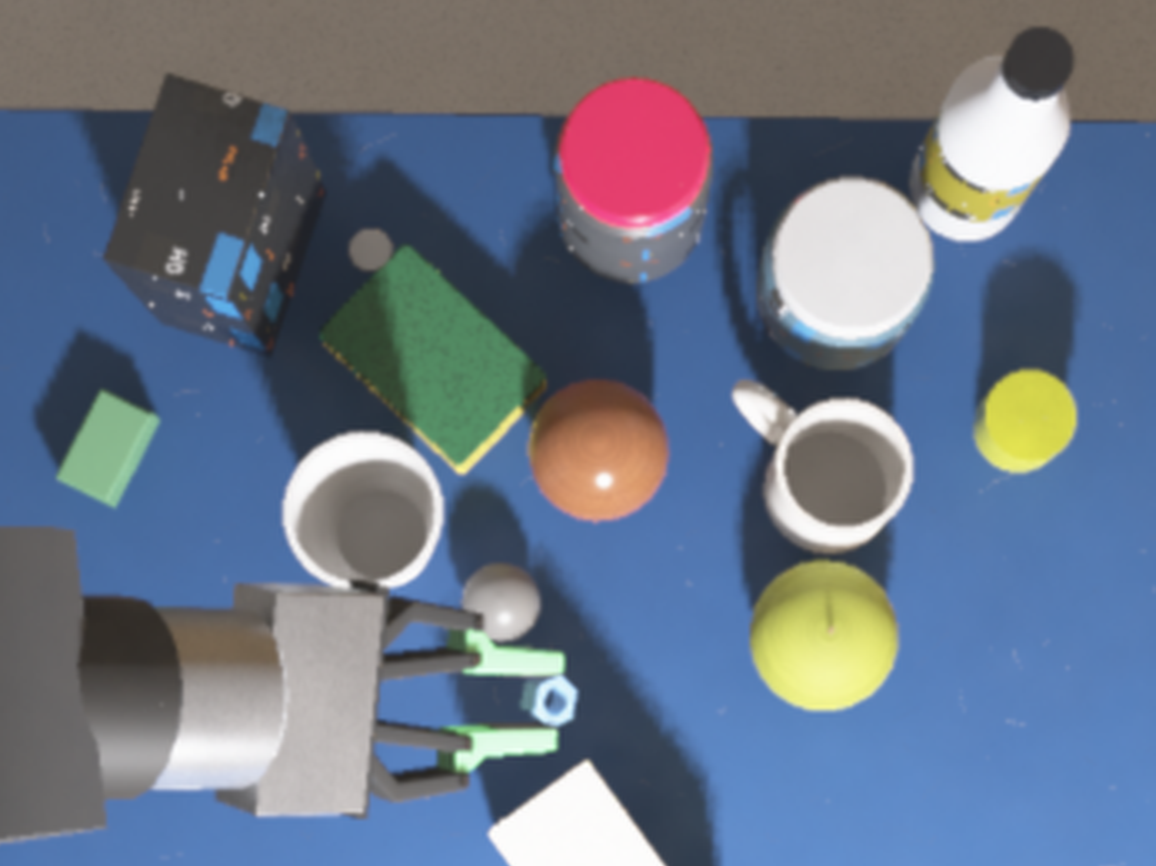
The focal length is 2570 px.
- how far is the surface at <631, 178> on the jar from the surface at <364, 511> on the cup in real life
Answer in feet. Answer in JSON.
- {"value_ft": 0.8}
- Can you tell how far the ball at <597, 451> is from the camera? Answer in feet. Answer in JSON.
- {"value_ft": 4.2}
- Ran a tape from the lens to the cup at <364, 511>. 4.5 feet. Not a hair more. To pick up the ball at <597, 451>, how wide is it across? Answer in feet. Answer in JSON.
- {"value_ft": 0.2}
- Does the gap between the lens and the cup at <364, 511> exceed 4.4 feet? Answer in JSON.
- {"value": true}
